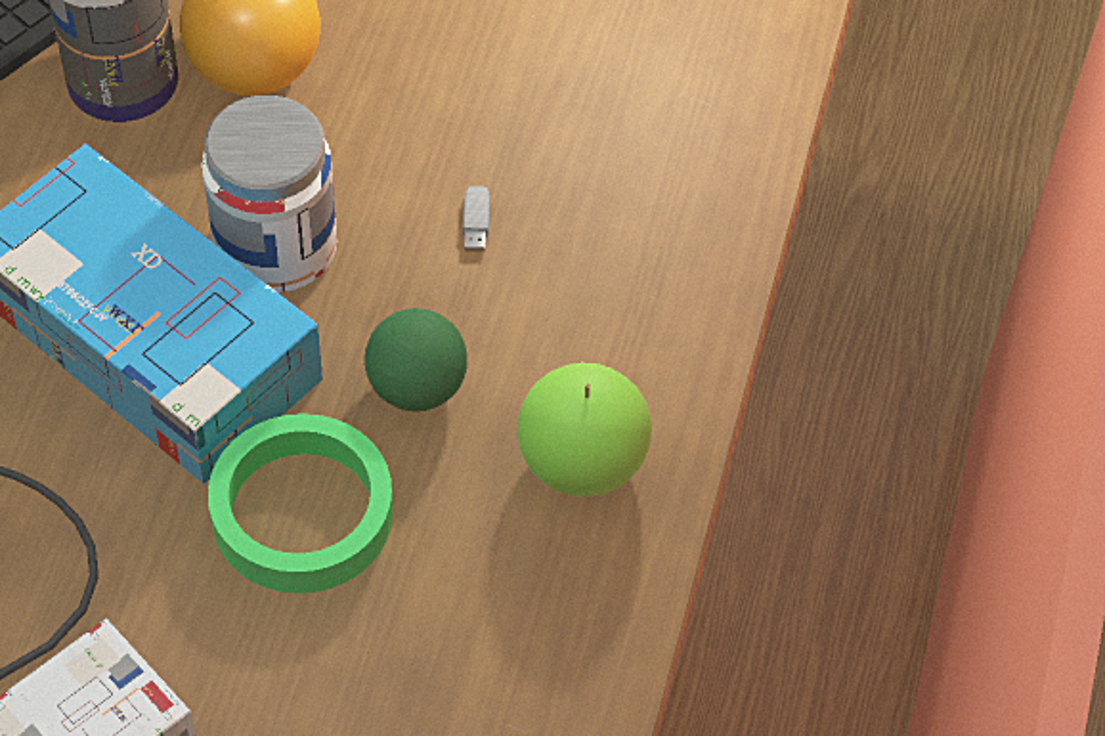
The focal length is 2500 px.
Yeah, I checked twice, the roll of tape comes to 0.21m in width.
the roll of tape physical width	0.21m.
